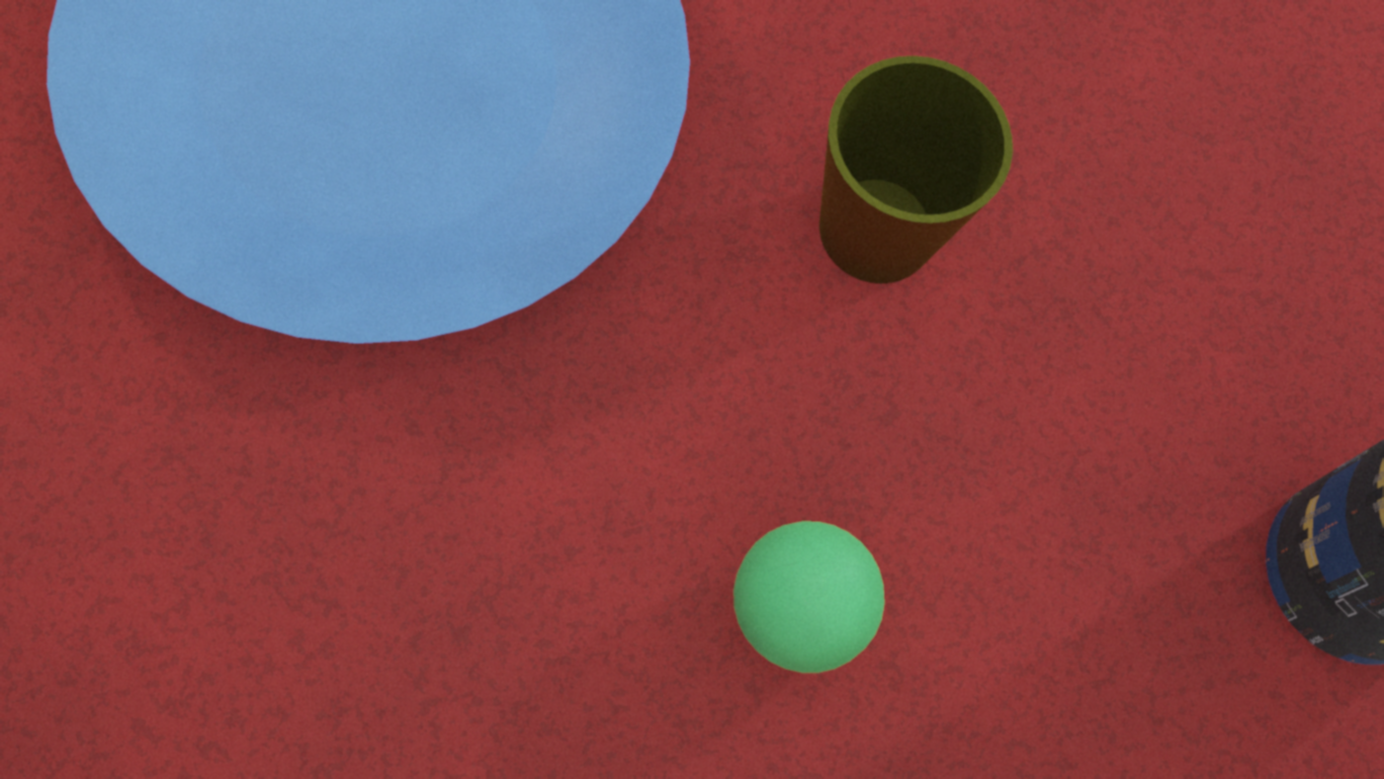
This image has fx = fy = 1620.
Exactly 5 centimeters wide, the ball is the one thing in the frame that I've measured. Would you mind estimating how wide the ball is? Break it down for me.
Actual span = 5.0 cm (from the question)
No estimate is needed, so the answer is 5.0 cm.
